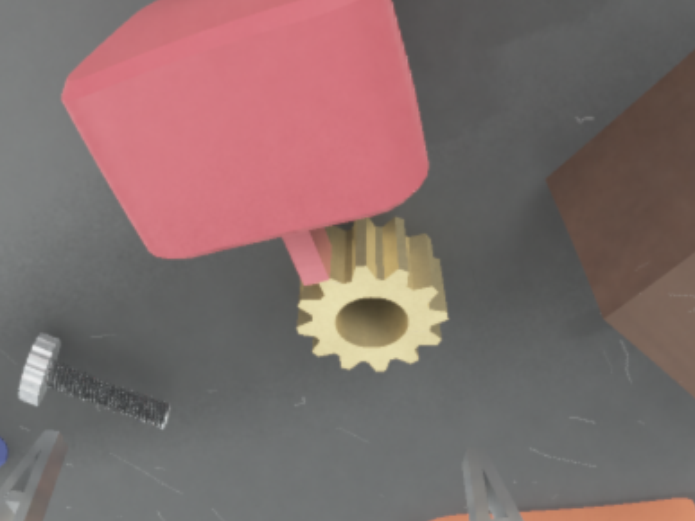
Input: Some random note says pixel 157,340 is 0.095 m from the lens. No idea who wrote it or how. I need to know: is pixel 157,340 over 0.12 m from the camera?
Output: yes
